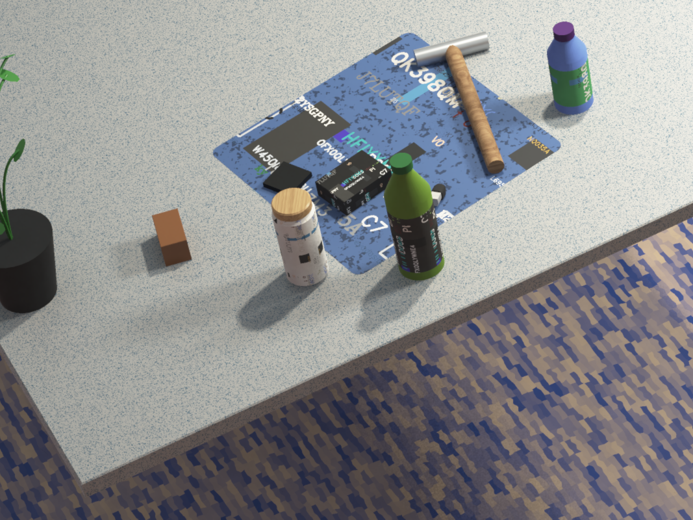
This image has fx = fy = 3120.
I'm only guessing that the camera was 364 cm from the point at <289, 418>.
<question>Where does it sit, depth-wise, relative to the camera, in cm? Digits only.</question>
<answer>524</answer>
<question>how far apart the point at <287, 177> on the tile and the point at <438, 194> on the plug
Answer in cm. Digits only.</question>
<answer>23</answer>
